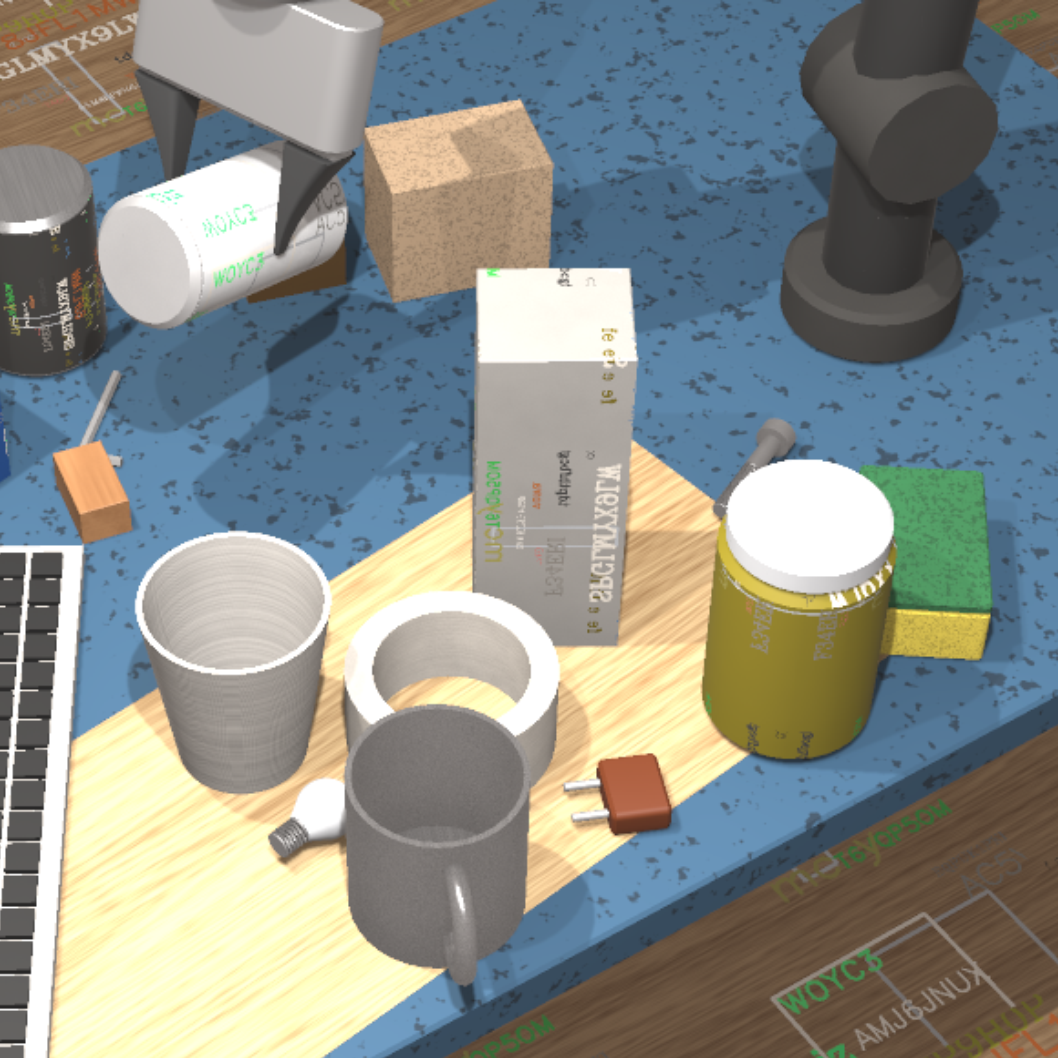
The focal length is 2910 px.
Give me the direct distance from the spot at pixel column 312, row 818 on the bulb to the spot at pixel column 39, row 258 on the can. 0.37 m
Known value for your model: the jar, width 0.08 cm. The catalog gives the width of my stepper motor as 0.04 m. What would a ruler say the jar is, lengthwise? Looks like 0.15 m.
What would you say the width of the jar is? About 0.08 m, going by the photo. Is 0.08 cm a typo?
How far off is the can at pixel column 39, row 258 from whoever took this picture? Depth: 1.55 m.
